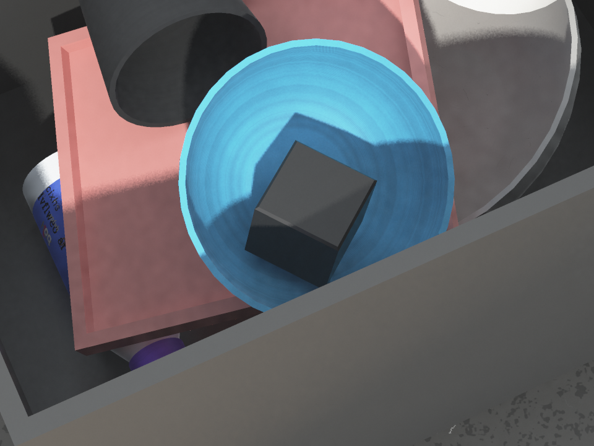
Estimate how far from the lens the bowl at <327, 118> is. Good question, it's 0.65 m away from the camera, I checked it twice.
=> 0.65 m
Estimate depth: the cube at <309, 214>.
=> ~0.603 m
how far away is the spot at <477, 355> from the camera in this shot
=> ~0.649 m
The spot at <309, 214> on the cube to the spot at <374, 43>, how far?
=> ~0.109 m
